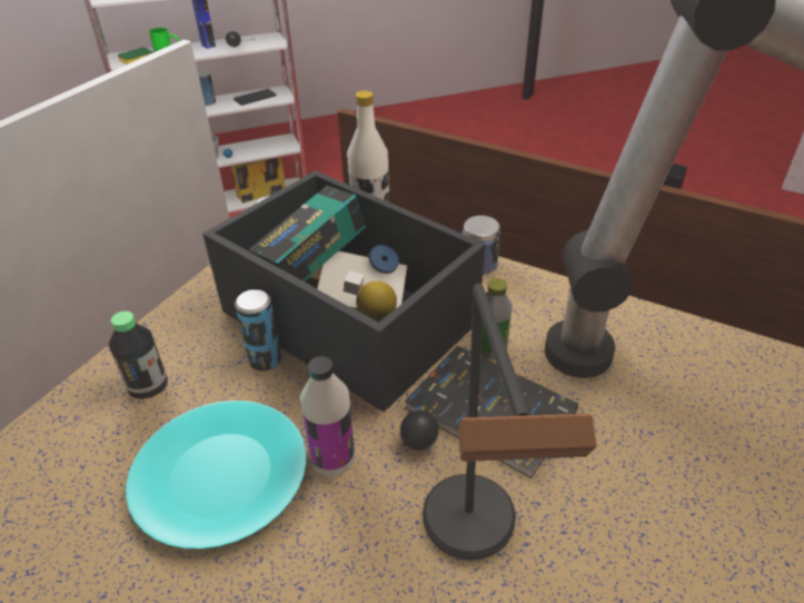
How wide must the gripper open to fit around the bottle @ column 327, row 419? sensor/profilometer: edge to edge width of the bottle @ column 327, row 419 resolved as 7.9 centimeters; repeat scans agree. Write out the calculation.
Actual size = 7.9 cm (given)
So the width is 7.9 cm.
